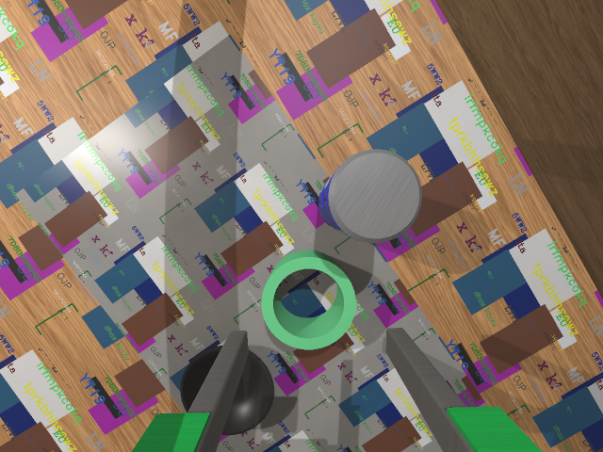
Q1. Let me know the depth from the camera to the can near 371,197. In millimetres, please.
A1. 176 mm

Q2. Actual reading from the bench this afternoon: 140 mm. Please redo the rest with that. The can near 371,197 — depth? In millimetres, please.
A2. 140 mm

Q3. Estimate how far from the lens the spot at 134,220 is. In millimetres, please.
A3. 228 mm

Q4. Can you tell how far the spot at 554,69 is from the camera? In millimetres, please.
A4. 930 mm

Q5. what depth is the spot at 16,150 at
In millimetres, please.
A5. 224 mm

